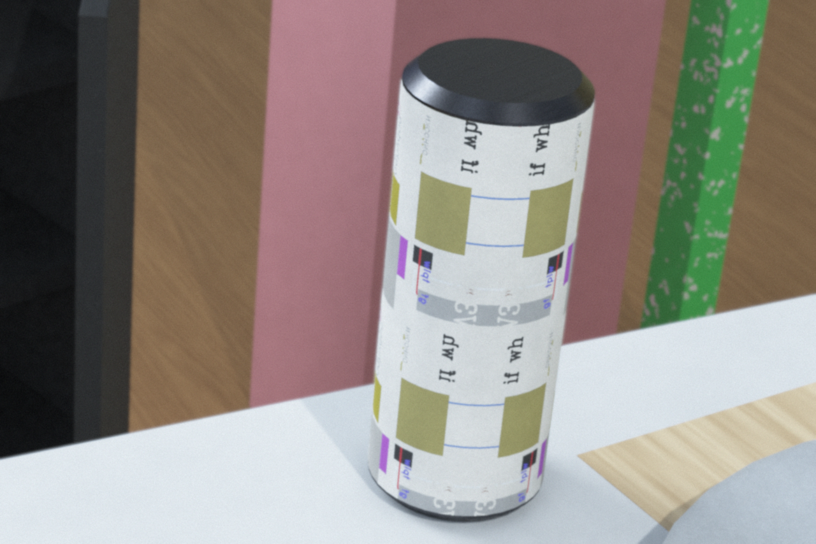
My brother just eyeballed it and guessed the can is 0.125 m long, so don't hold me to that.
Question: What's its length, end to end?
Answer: Roughly 0.14 m

